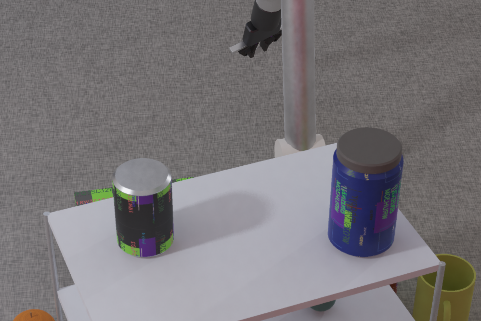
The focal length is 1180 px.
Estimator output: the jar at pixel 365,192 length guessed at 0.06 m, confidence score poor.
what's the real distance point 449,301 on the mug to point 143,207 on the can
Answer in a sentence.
A straight line from point 449,301 on the mug to point 143,207 on the can would be 0.53 m long.

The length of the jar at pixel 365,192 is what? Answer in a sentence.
The overall length of the jar at pixel 365,192 works out to 0.16 m.

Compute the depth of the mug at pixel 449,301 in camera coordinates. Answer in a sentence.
The mug at pixel 449,301 is at a depth of 1.71 m.

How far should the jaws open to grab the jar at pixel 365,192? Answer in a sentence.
Edge to edge, the jar at pixel 365,192 spans 0.08 m.

